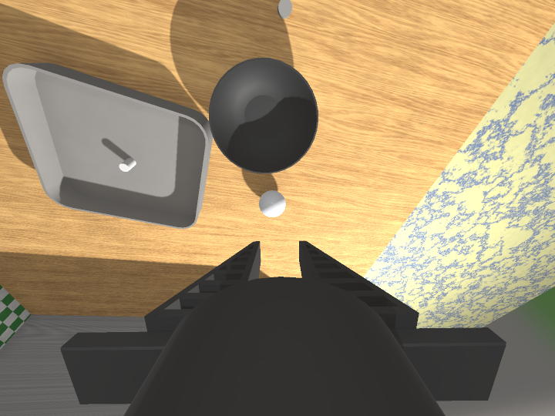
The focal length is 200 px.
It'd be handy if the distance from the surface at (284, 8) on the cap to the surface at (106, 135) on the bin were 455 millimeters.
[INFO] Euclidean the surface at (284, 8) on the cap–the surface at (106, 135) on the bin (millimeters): 403
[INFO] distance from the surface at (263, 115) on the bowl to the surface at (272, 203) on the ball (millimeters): 187
